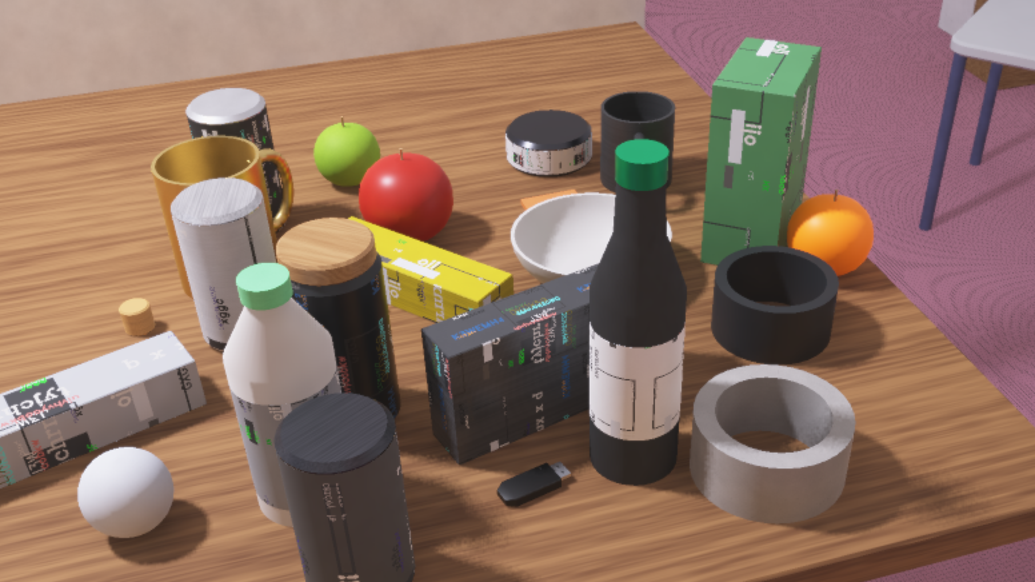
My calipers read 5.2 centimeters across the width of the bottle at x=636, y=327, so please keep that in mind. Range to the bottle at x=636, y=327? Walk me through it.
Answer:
Real size ≈ 5.2 cm (from the question)
Edge pixels: (590, 312), (684, 312)
Size in pixels = 684 - 590 = 94 px
Focal length ≈ 1120 px
Depth = focal length × real size / size in pixels = 1120 × 5.2 / 94 = 62.0 cm
